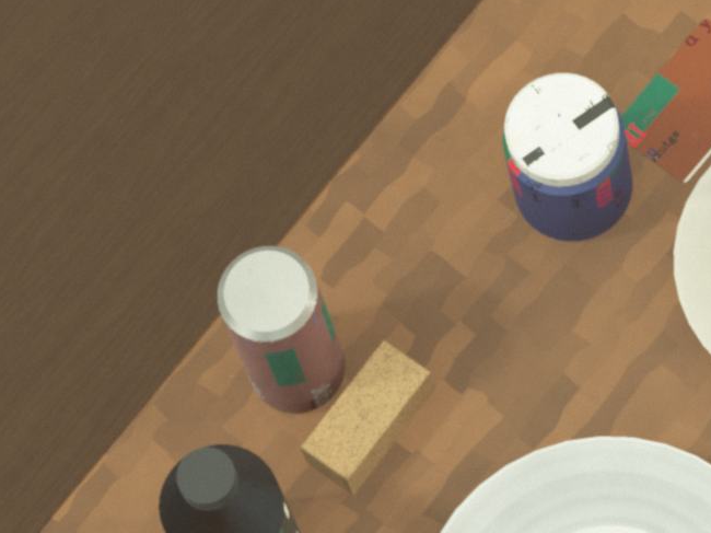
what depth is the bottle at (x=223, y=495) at 2.33 metres
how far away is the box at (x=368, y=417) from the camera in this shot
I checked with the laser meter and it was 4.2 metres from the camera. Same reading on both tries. 4.2 metres
